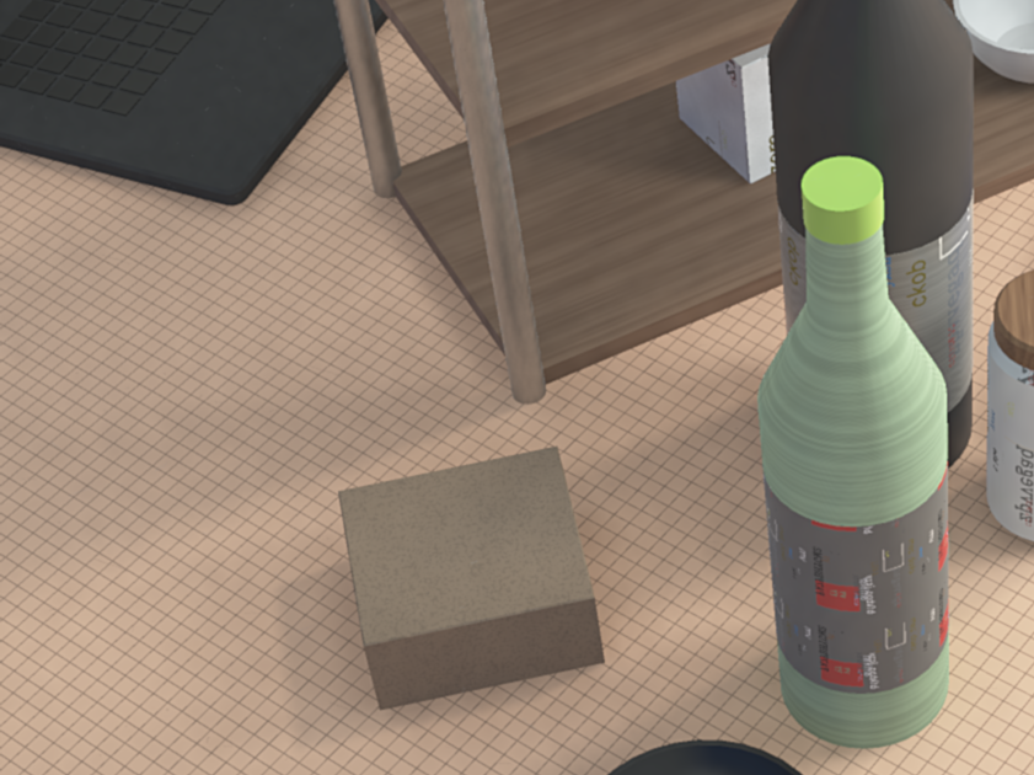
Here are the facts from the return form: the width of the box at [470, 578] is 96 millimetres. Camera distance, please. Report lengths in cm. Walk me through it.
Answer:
Physical span ≈ 9.6 cm (your figure)
Edge pixels: (356, 601), (583, 553)
Span in pixels = √((583 − 356)² + (601 − 553)²) = 232 px
Focal length ≈ 2730 px
Distance from the camera = focal length × physical span ÷ span in pixels = 2730 × 9.6 ÷ 232 = 113.0 cm
